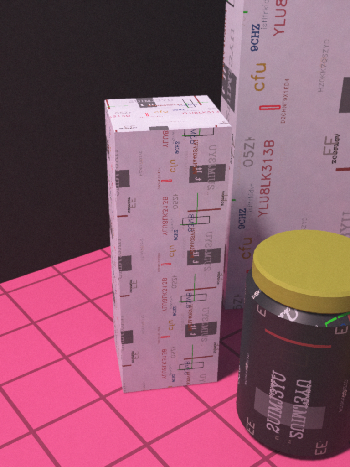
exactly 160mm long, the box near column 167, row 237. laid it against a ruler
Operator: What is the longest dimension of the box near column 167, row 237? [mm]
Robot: 160
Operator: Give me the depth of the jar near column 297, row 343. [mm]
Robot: 284
